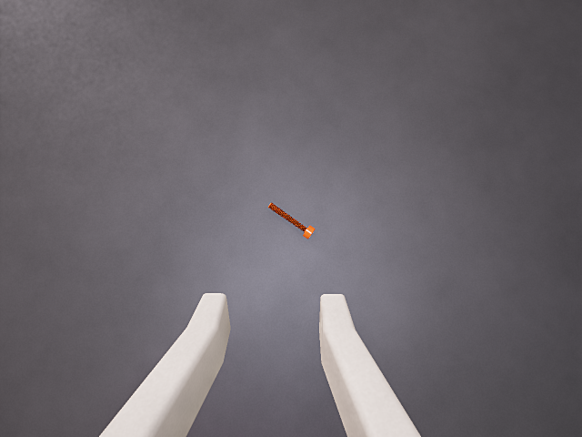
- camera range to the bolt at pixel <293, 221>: 20.7 cm
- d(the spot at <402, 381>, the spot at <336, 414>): 4.1 cm
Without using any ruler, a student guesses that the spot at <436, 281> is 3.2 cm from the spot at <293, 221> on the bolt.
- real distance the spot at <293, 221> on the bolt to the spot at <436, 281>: 9.1 cm
